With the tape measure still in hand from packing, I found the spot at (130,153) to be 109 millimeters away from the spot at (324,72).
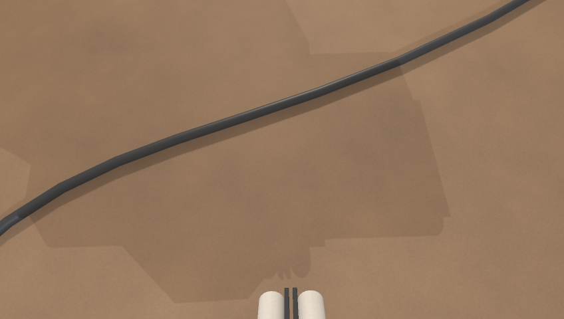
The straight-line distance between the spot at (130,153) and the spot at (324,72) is 109 millimeters.
